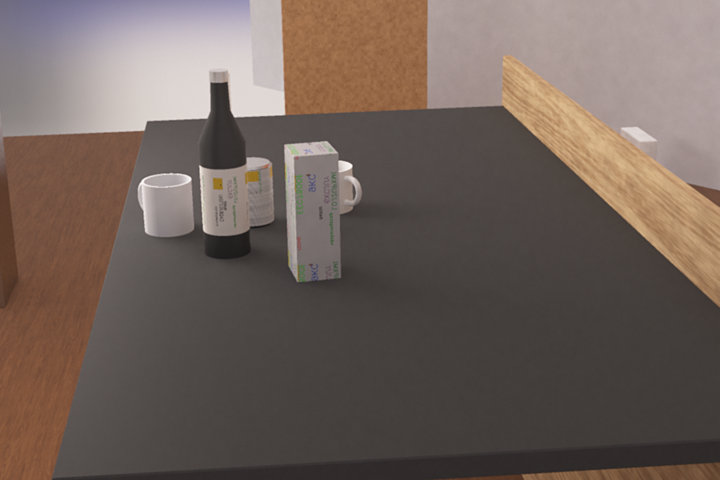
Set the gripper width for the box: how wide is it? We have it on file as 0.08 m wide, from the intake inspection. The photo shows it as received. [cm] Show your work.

Physical size: about 8.0 cm (as stated)
Answer: 8.0 cm
